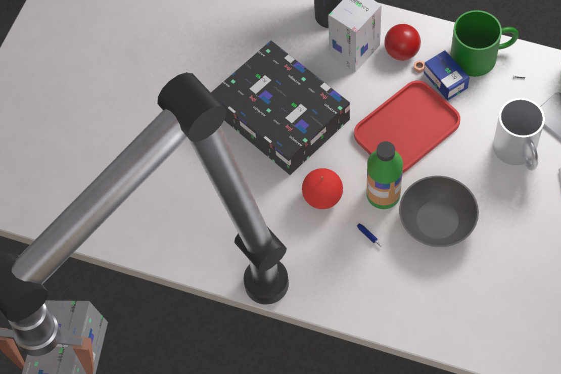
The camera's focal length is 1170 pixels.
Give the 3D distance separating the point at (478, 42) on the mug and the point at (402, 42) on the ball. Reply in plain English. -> From the point at (478, 42) on the mug to the point at (402, 42) on the ball it is 0.16 m.
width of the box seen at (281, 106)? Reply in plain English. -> The true width of the box seen at (281, 106) is 0.2 m.
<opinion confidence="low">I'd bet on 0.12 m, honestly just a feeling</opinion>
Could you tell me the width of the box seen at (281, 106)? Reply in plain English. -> The box seen at (281, 106) measures 0.2 m across.
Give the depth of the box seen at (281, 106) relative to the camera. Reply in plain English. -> The range from the camera to the box seen at (281, 106) is 2.04 m.
